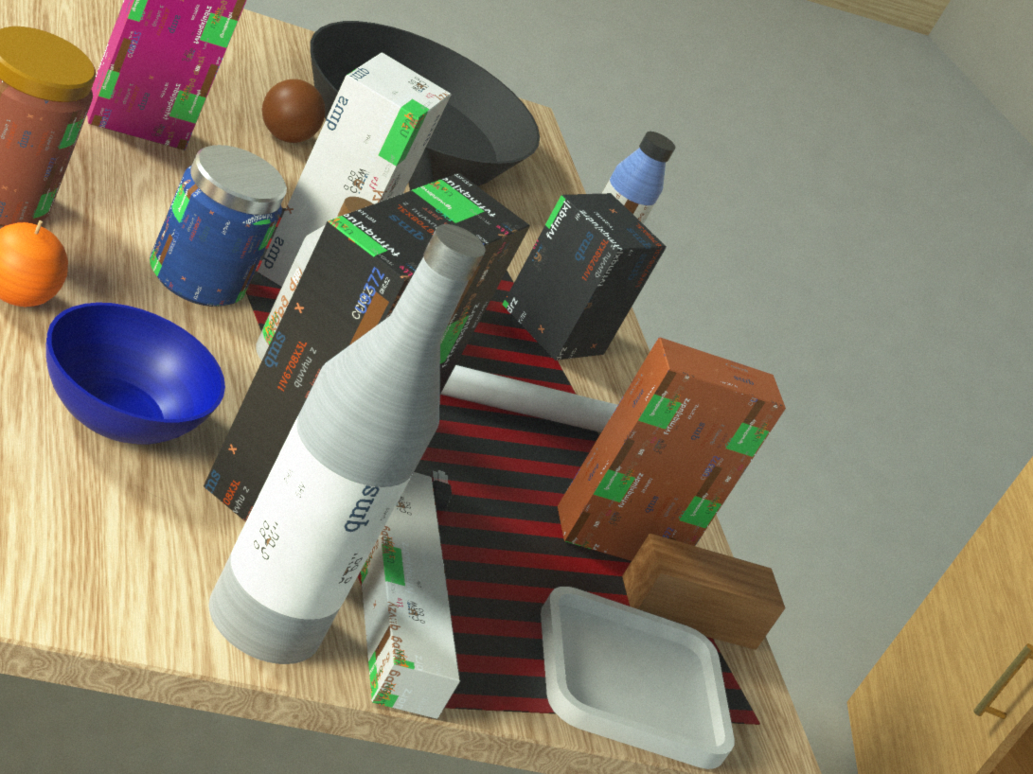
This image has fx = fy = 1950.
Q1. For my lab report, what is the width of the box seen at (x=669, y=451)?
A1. 0.1m

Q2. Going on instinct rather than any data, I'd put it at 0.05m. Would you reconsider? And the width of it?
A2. 0.1m

